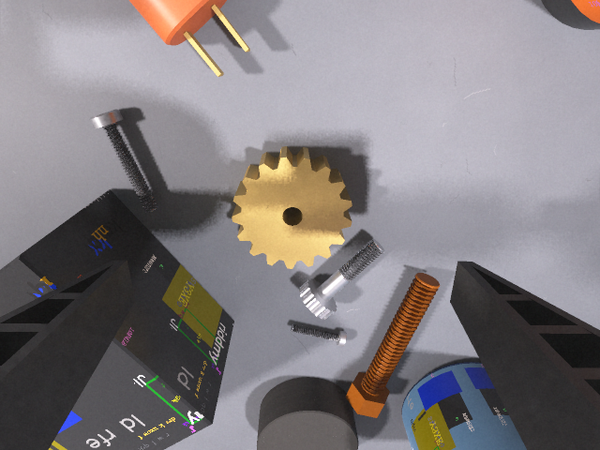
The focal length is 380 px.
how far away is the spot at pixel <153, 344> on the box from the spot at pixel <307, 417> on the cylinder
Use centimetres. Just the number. 9.5
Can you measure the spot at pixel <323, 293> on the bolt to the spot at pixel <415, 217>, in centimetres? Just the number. 5.4
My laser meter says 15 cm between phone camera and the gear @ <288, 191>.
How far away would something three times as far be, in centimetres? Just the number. 45
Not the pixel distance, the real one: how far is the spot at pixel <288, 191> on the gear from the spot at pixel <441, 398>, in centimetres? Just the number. 13.6
